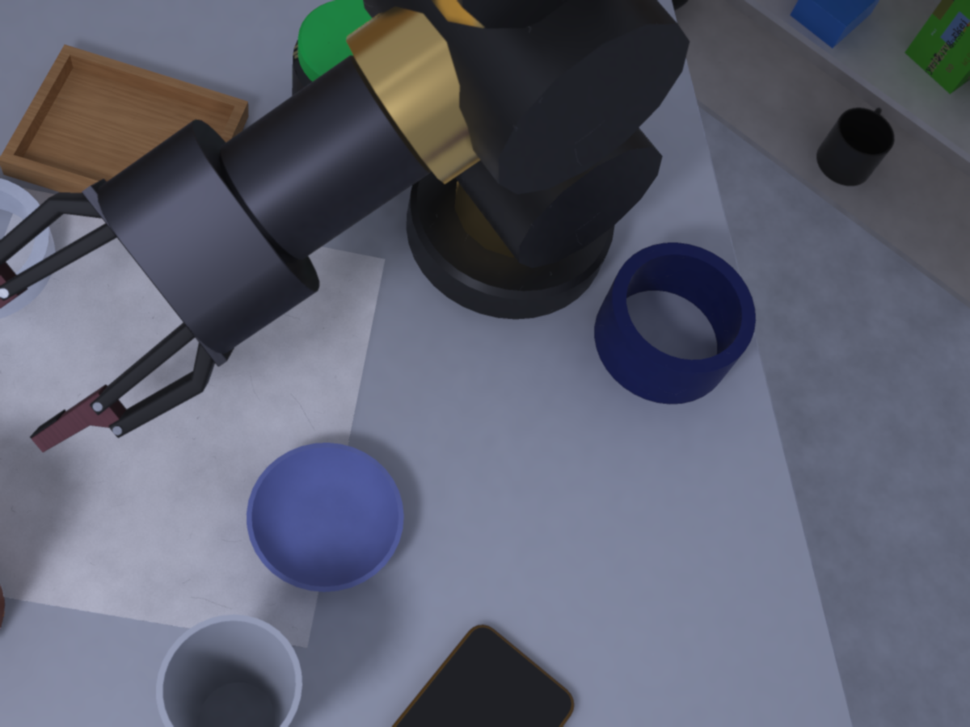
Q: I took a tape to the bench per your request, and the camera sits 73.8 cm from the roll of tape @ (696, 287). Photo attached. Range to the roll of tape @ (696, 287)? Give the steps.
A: Depth ~ 73.8 cm (given)
So the depth is 73.8 cm.
